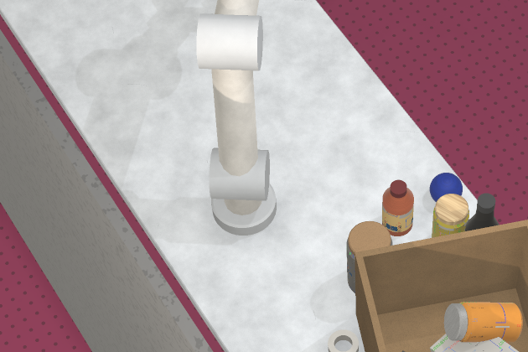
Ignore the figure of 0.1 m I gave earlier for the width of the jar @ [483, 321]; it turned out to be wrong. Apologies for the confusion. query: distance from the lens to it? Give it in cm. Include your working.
Real size ≈ 6.2 cm
Edges: (483, 303), (483, 341)
Apparent size = 341 - 303 = 38 px
Focal length ≈ 1500 px
Depth = focal length * real size / apparent size = 1500 * 6.2 / 38 = 244.7 cm
